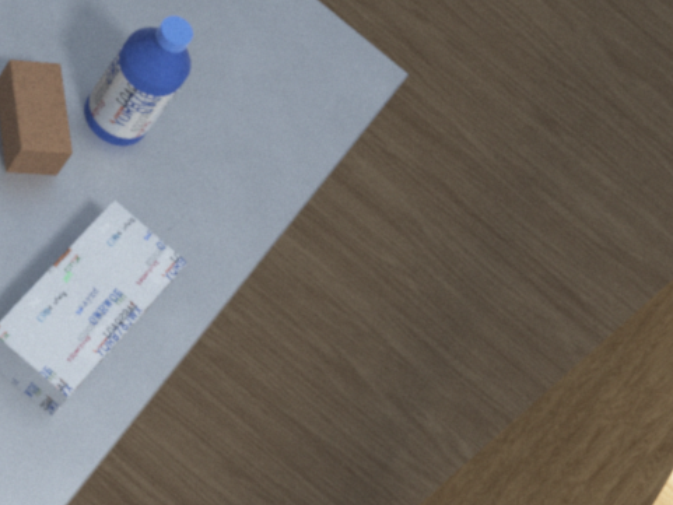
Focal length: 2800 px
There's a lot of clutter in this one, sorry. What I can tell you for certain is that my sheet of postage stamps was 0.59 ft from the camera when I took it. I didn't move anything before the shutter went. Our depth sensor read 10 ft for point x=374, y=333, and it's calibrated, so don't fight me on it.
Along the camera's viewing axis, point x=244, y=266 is 7 ft out.
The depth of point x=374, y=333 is 10 ft.
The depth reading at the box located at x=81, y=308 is 6 ft.
